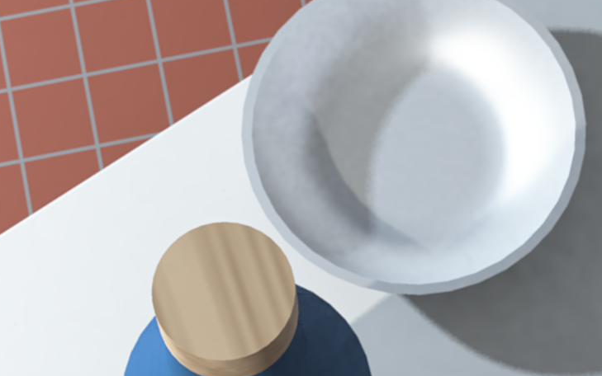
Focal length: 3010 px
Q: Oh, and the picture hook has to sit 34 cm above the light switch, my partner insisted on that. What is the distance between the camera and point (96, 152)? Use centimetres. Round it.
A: 97 cm
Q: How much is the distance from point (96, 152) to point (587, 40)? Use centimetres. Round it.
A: 18 cm
